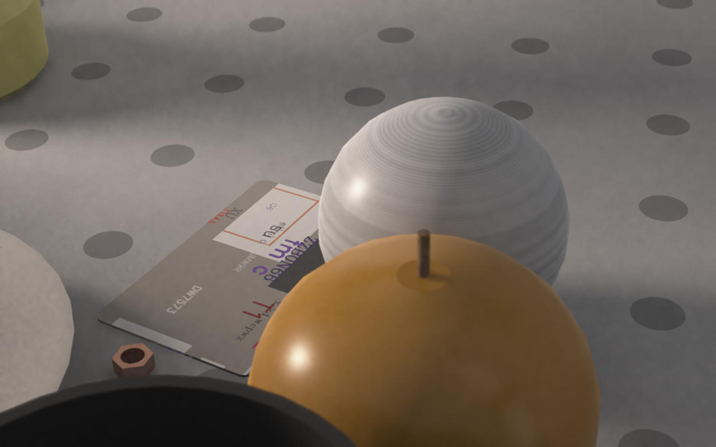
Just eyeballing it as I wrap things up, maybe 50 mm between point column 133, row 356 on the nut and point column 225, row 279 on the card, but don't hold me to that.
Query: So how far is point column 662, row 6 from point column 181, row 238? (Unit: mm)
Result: Point column 662, row 6 and point column 181, row 238 are 252 mm apart.
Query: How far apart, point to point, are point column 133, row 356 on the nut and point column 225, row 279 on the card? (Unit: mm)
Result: Between point column 133, row 356 on the nut and point column 225, row 279 on the card, the distance is 42 mm.
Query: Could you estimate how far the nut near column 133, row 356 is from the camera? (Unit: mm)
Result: Relative to the camera, the nut near column 133, row 356 sits at a depth of 325 mm.
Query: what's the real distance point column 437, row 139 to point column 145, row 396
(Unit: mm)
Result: A string stretched from point column 437, row 139 to point column 145, row 396 would measure 117 mm.
